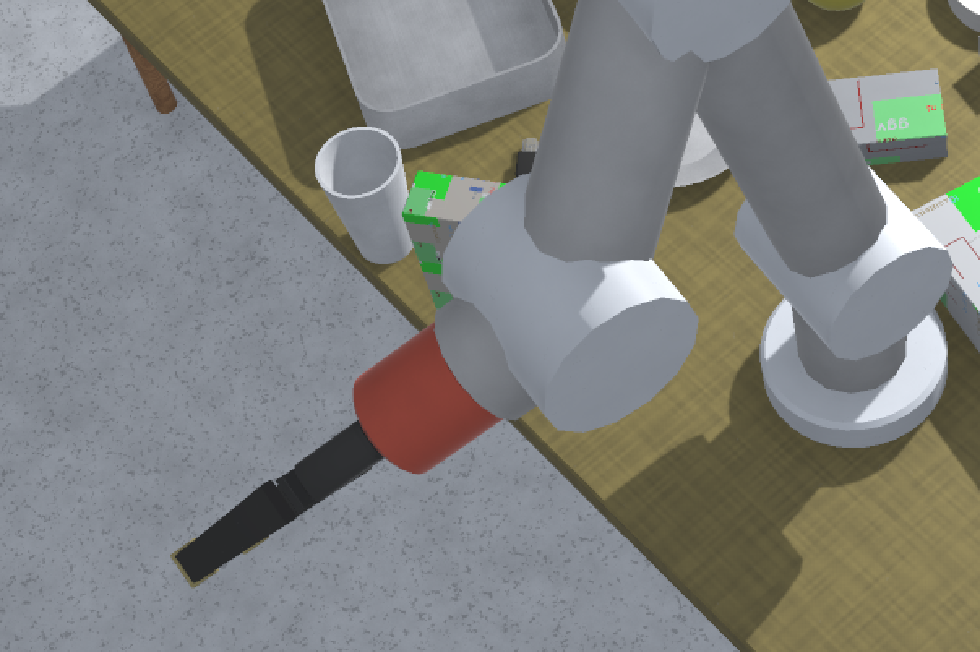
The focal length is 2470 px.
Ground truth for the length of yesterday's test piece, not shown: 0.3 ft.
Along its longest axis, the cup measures 0.4 ft.
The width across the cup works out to 0.2 ft.
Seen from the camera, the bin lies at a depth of 7 ft.
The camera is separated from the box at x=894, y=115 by 6.5 ft.
